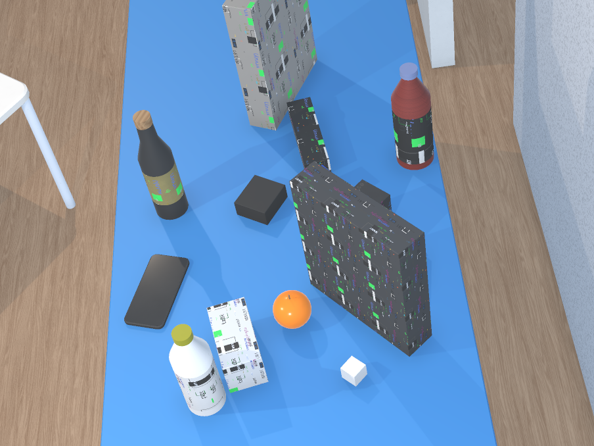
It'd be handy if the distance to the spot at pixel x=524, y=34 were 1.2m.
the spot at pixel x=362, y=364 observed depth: 1.7m.
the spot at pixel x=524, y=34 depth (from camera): 2.8m.
